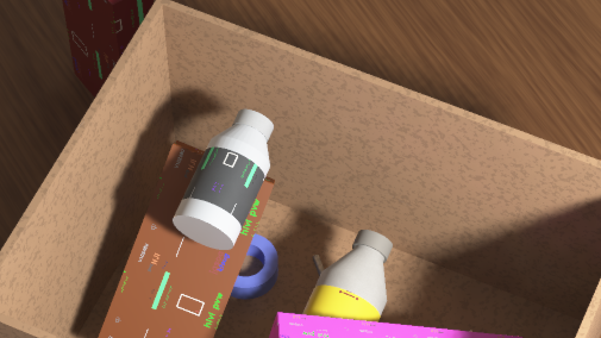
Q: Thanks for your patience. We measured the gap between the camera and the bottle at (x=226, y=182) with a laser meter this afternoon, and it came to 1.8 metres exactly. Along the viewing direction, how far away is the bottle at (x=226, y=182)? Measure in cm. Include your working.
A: Distance = 180.0 cm (as stated)
So the depth is 180.0 cm.
